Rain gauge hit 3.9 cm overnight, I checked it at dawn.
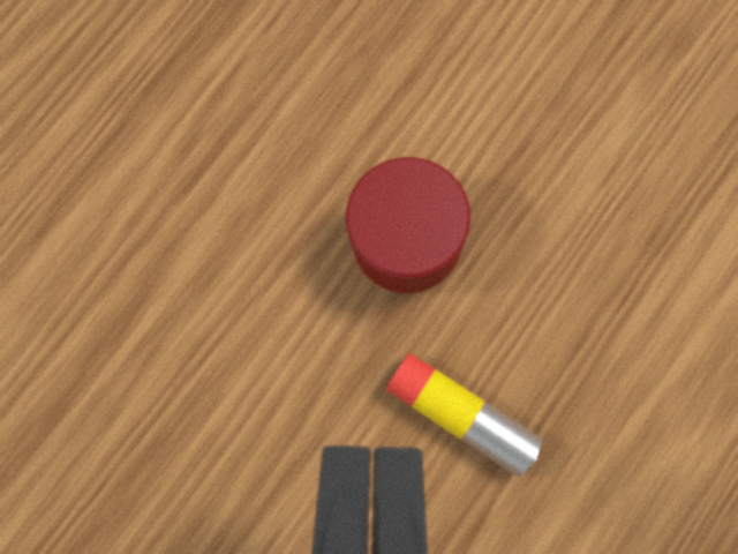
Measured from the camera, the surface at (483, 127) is 24.7 cm away.
